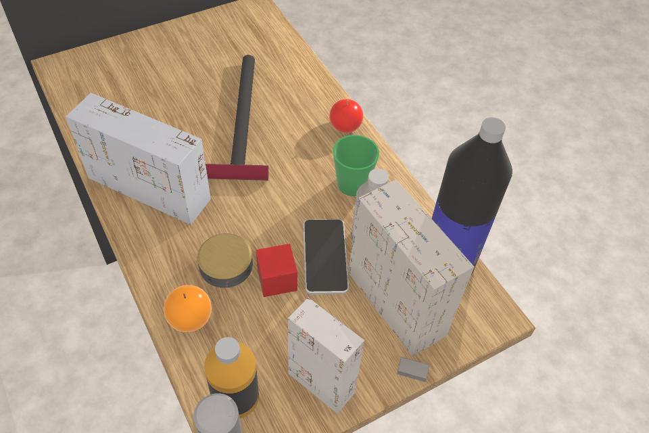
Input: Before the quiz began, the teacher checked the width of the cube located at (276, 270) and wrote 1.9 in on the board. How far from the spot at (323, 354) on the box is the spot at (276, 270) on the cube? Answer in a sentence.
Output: A straight line from the spot at (276, 270) on the cube to the spot at (323, 354) on the box would be 7.1 in long.
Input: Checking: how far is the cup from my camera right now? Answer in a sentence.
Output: The distance between the lens and the cup is 39.5 in.
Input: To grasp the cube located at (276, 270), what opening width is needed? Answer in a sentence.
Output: The span of the cube located at (276, 270) from edge to edge is 1.9 in.
